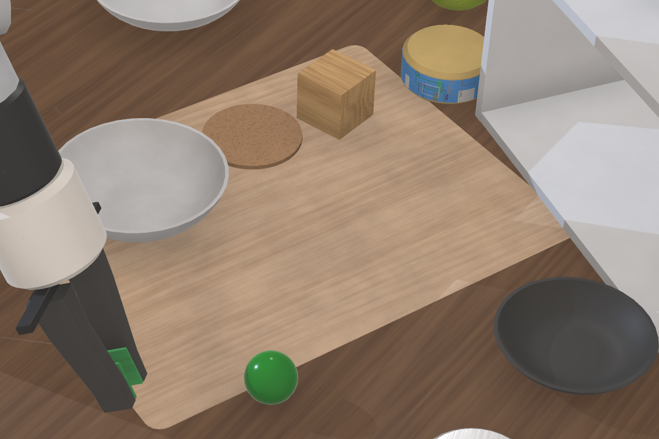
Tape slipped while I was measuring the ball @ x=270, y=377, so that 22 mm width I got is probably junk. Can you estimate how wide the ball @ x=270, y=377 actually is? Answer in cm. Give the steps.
Distance ≈ 115.2 cm
Opposite edges: (244, 377), (297, 377)
Size in pixels = 297 - 244 = 53 px
Focal length ≈ 1590 px
Physical size = distance * size in pixels / focal length = 115.2 * 53 / 1590 = 3.8 cm
